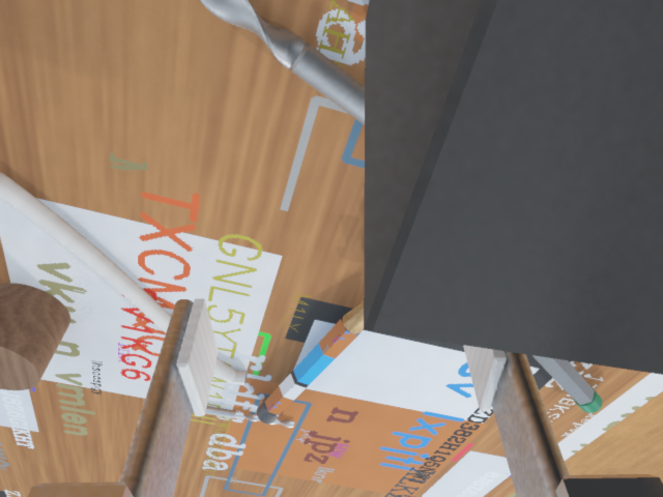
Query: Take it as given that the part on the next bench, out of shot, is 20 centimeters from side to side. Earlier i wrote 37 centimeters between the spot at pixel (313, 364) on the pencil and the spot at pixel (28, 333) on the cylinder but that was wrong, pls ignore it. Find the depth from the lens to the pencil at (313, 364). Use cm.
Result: around 21.3 centimeters
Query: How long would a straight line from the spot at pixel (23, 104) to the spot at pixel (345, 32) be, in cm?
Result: around 9.5 centimeters
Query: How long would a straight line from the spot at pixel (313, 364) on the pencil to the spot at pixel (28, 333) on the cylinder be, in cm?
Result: around 10.9 centimeters
